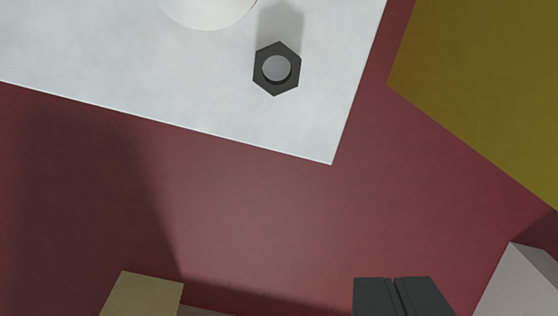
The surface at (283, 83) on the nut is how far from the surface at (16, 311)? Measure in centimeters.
Roughly 154.7 centimetres.
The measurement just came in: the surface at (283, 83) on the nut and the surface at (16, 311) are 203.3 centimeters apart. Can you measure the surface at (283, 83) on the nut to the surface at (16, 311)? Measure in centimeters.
203.3 centimetres.
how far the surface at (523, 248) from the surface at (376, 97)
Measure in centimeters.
Roughly 91.8 centimetres.
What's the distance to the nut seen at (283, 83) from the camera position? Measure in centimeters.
Roughly 49.6 centimetres.
